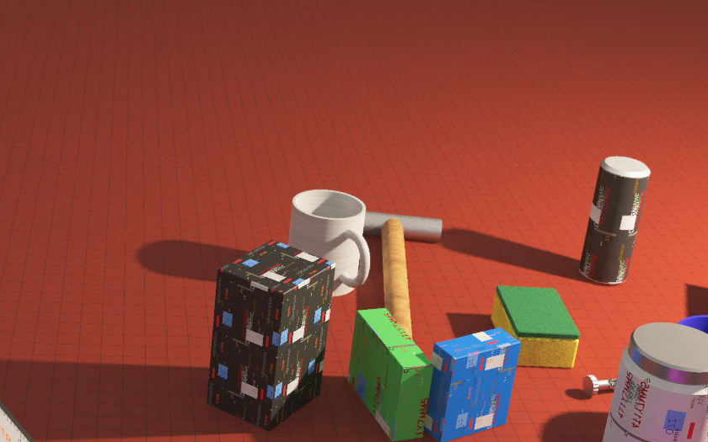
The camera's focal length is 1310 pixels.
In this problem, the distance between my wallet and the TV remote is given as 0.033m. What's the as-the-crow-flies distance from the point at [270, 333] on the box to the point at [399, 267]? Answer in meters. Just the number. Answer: 0.318
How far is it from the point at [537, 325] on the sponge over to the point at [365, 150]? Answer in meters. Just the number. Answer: 0.545
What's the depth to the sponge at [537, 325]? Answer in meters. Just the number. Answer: 1.244
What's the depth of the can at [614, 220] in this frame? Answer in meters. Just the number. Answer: 1.398
